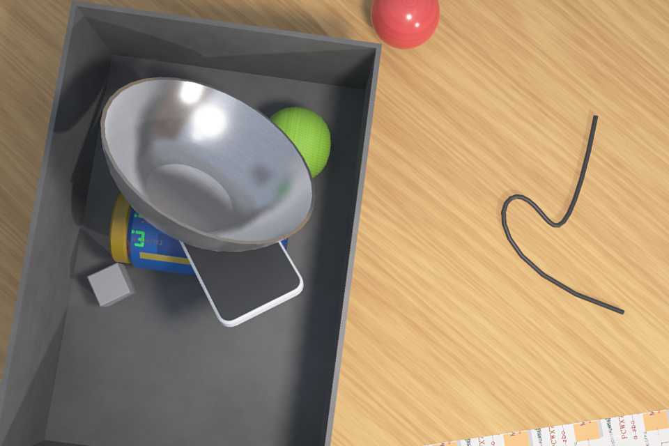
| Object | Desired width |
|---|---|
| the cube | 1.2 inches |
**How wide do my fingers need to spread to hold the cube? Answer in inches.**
roughly 1.3 inches

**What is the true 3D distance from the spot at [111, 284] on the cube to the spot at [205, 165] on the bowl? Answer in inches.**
roughly 5.7 inches

